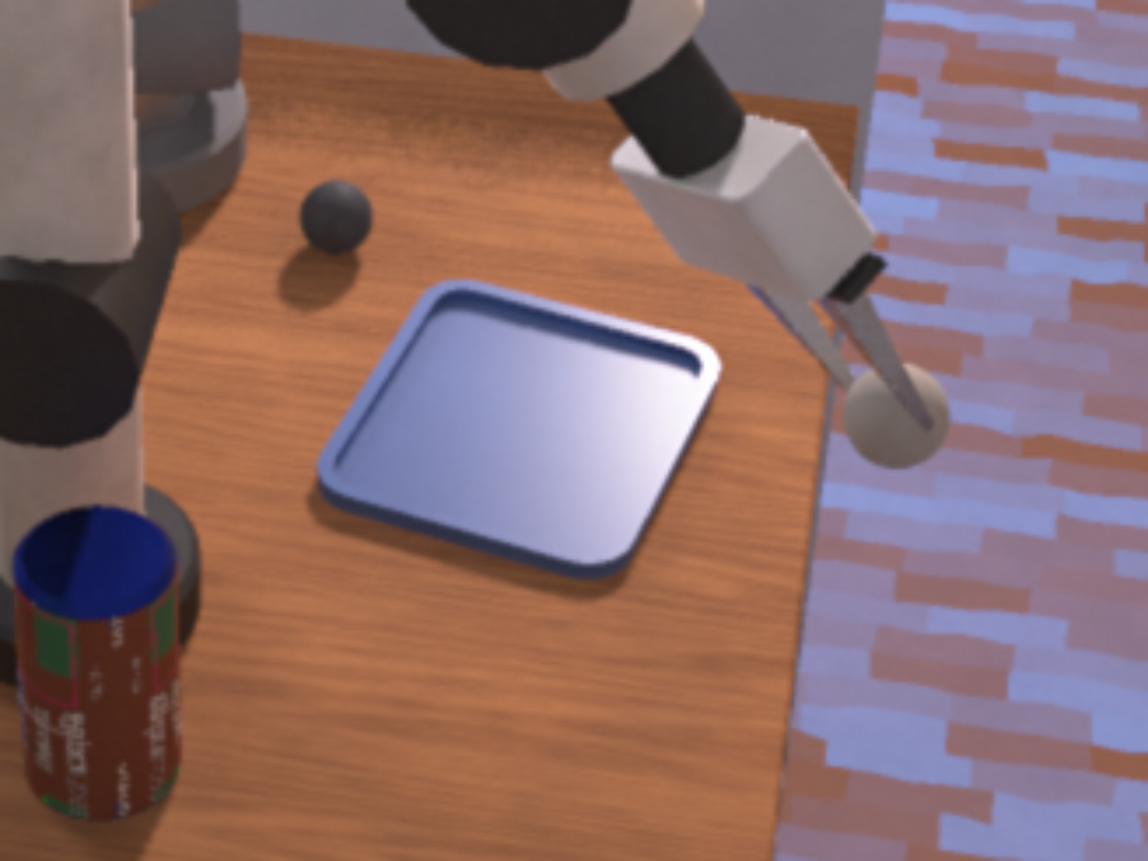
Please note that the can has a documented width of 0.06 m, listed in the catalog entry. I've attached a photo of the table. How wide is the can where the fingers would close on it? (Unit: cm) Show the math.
Actual span = 6.0 cm (from the question)
There's nothing to calculate: the width is 6.0 cm.
